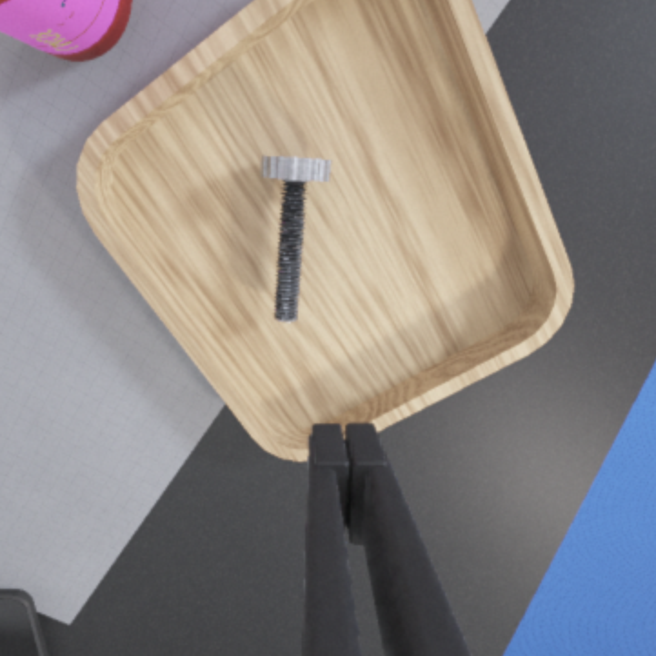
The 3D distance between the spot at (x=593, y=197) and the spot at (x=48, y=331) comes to 10.7 inches.
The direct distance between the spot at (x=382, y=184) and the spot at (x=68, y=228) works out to 5.8 inches.
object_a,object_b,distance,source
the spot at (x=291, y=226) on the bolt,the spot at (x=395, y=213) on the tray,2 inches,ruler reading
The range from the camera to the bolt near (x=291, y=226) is 7.6 inches.
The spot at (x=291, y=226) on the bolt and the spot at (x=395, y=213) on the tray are 2 inches apart.
